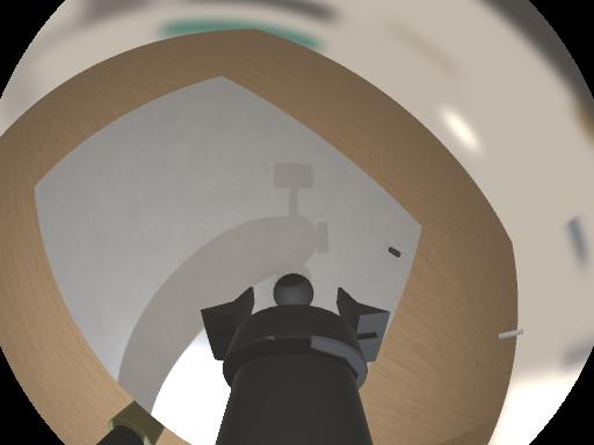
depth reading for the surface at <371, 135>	206 cm.
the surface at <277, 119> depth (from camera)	56.2 cm.
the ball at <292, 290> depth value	28.5 cm.
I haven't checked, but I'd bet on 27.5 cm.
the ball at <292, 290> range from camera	28.5 cm.
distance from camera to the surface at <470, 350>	118.2 cm.
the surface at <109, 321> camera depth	20.5 cm.
